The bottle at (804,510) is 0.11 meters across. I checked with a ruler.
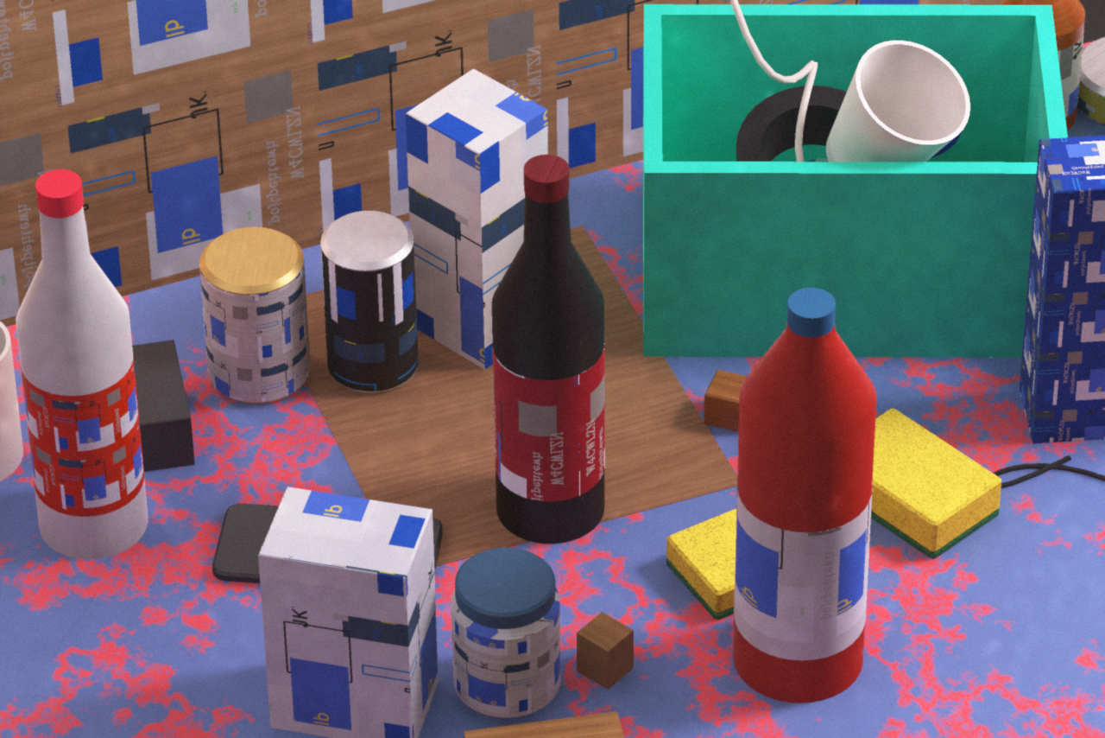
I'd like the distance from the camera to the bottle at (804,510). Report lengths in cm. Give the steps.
Real span ~ 11.0 cm (as stated)
Endpoints: (737, 492), (871, 498)
Apparent span = sqrt((871 - 737)**2 + (498 - 492)**2) = 134 px
Focal length ~ 4440 px
Distance = focal length * real span / apparent span = 4440 * 11.0 / 134 = 364.5 cm
